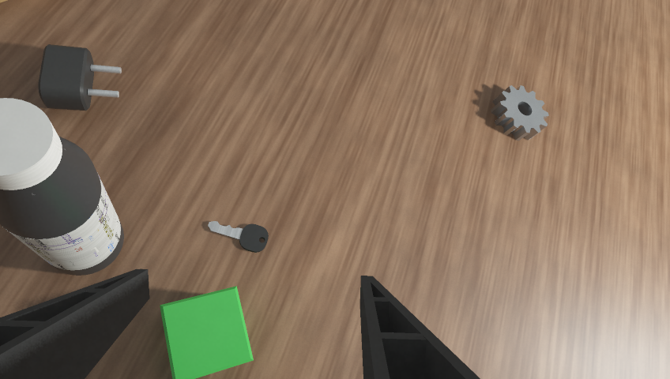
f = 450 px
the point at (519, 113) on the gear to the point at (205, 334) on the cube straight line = 31.3 centimeters
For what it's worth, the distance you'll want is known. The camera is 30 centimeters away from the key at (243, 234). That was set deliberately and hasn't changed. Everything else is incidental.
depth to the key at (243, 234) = 30 centimeters
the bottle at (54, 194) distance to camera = 17.7 centimeters
